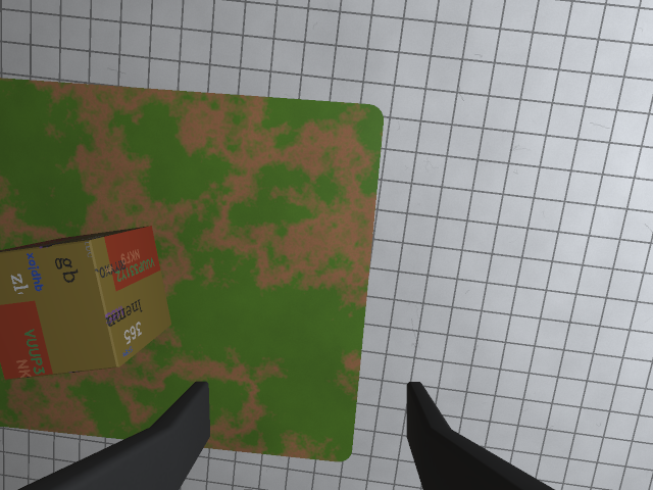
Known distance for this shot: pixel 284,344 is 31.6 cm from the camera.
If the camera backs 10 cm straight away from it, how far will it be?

41.6 cm.

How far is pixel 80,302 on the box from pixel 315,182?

16.4 cm.

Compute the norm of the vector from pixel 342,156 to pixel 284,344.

14.5 cm.

